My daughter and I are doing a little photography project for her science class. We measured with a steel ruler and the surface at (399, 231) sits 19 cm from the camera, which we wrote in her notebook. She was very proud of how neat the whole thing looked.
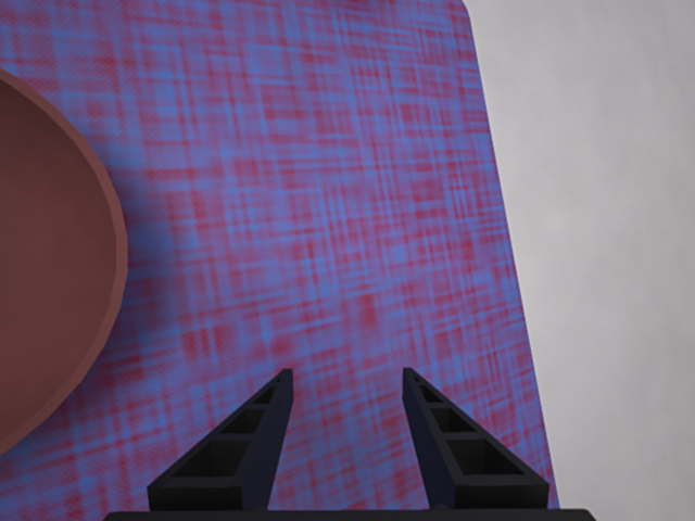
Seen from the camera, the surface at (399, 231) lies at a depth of 19 cm.
